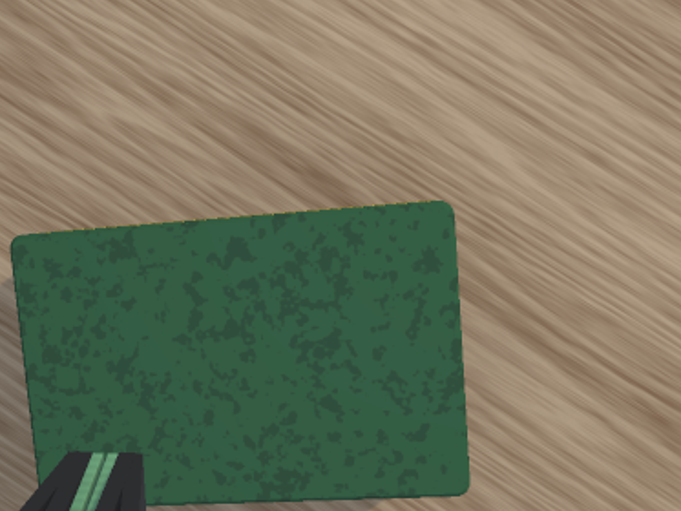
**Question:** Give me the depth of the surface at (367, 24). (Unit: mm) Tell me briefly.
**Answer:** Close to 204 mm.

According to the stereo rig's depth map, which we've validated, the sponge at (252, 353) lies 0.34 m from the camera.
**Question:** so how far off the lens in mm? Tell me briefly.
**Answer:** 340 mm.

